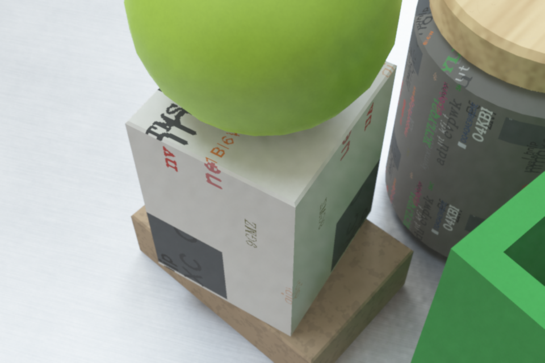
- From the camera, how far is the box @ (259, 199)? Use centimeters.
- 20 centimetres.
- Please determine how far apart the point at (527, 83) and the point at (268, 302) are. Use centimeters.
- 10 centimetres.
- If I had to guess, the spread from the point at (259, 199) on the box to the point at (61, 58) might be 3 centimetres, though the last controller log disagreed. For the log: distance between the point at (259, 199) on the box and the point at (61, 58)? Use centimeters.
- 21 centimetres.
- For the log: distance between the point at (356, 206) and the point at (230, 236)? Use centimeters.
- 5 centimetres.
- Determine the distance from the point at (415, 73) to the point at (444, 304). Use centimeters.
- 10 centimetres.
